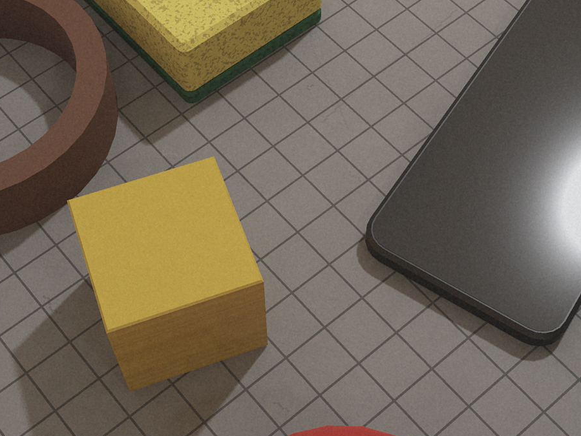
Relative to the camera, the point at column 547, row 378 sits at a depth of 11.8 in.
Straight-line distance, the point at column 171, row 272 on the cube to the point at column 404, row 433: 3.3 in.
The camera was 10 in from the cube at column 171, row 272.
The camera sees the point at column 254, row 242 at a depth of 12 in.
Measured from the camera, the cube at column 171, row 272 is 10 in away.
